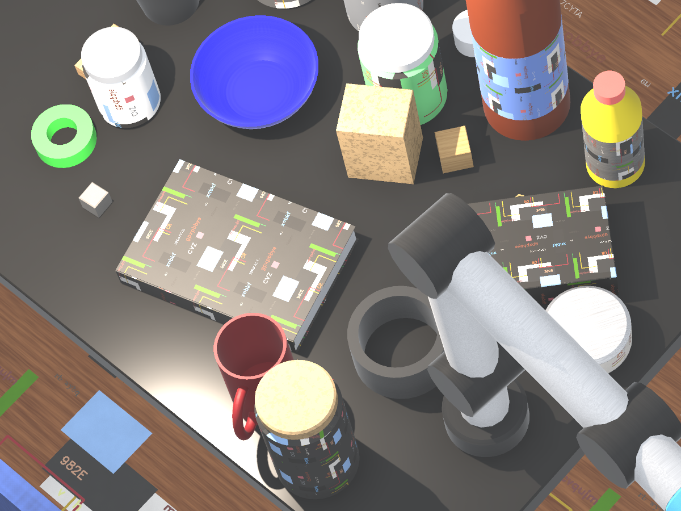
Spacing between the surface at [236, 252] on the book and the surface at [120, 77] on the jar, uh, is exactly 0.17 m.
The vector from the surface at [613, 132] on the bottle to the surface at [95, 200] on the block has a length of 0.42 m.
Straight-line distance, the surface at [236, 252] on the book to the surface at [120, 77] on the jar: 0.17 m.
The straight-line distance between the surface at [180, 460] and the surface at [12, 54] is 0.6 m.
